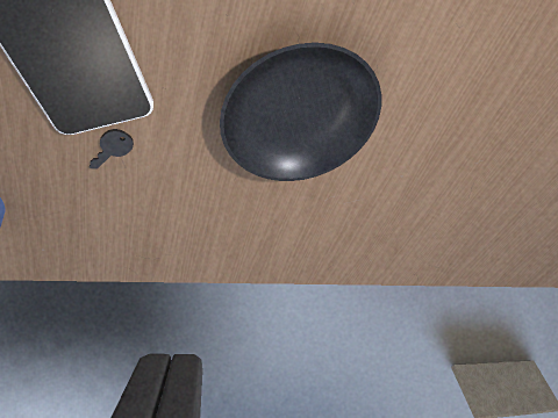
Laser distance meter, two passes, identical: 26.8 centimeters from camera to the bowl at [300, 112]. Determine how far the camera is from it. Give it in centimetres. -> 26.8 centimeters
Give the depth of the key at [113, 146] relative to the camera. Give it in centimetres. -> ~26.2 centimeters
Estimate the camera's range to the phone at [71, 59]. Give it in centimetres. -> ~21.7 centimeters
